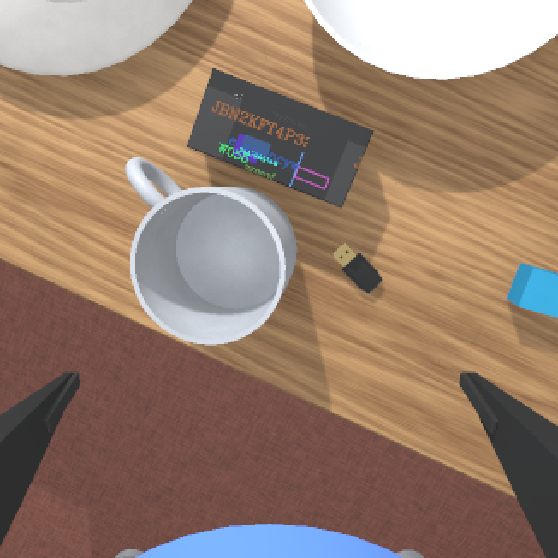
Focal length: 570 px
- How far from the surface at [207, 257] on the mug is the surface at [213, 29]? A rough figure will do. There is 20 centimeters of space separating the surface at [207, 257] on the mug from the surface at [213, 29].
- It's 20 centimeters.
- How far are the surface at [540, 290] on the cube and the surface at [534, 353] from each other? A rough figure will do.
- 7 centimeters
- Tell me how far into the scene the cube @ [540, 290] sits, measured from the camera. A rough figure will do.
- Depth: 48 centimeters.
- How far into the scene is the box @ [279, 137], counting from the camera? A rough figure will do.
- 45 centimeters.
